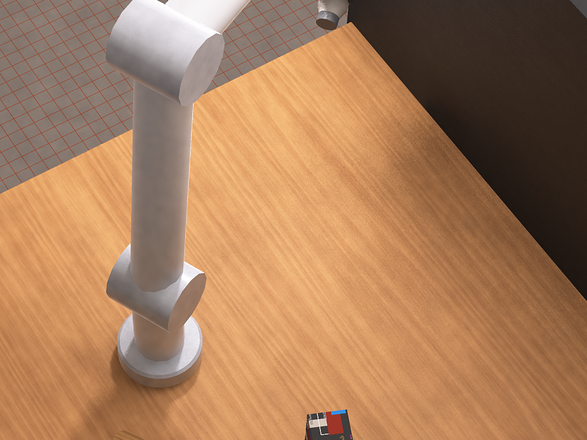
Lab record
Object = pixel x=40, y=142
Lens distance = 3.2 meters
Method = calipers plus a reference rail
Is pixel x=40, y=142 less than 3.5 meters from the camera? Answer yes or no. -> yes
